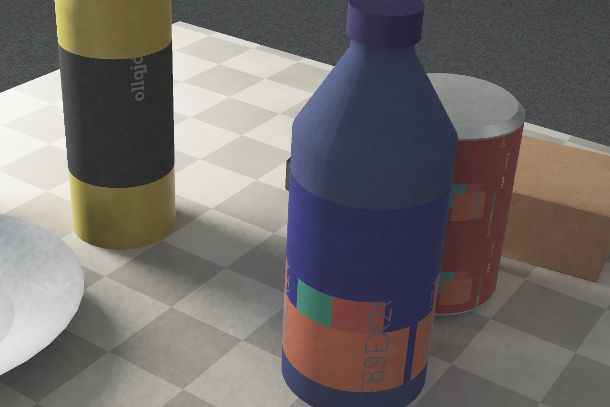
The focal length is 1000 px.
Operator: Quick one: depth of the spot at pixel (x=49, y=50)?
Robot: 272.9 centimetres
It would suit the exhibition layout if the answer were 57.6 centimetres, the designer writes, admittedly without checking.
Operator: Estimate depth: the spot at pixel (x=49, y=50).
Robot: 272.9 centimetres
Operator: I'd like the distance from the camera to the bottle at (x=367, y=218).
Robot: 40.1 centimetres
